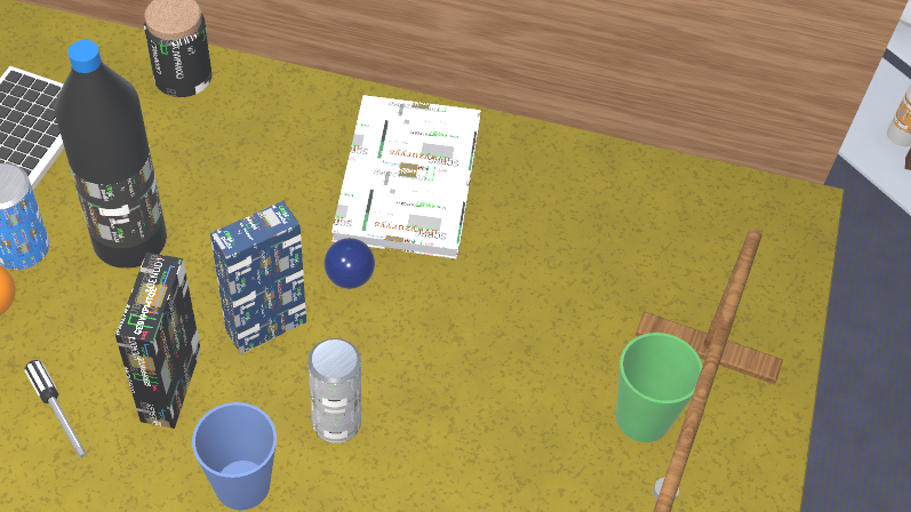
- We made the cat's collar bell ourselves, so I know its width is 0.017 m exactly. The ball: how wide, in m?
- My estimate is 0.06 m.
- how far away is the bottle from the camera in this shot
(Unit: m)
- That's 1.37 m.
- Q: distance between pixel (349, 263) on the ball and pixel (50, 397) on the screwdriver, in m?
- About 0.36 m, straight-line.
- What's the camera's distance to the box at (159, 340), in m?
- It's about 1.29 m away.
